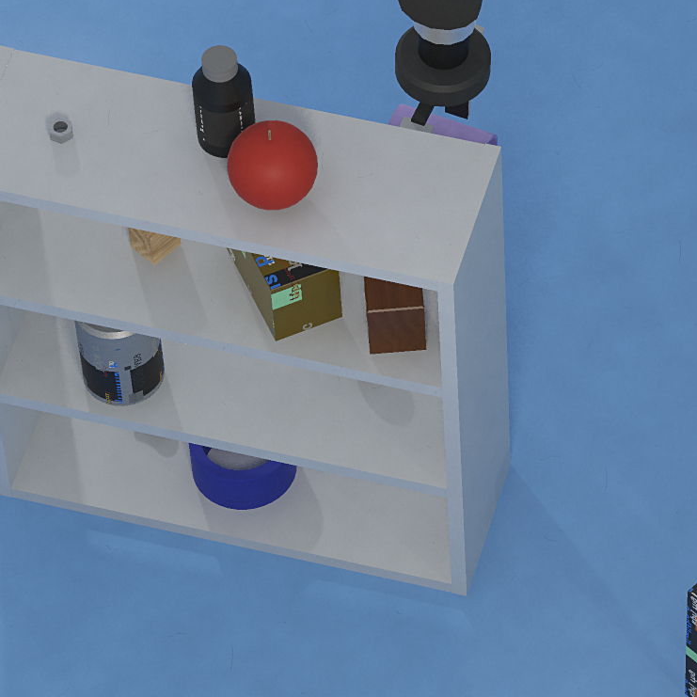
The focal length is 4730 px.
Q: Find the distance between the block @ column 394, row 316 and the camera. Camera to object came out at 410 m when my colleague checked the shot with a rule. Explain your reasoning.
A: 410 m can't be right, so I'll go by the picture.
Physical span ~ 4.9 cm
Opposite edges: (367, 315), (423, 311)
Apparent span = sqrt((423 - 367)**2 + (315 - 311)**2) = 56 px
Depth = focal length * physical span / apparent span = 4730 * 4.9 / 56 = 413.9 cm
